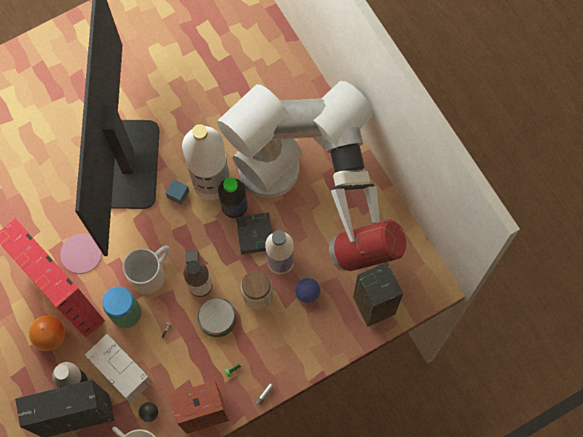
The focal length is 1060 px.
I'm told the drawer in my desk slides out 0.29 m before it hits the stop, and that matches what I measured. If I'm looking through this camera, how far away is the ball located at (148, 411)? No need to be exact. 2.3 m
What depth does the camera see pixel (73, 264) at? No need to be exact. 2.4 m
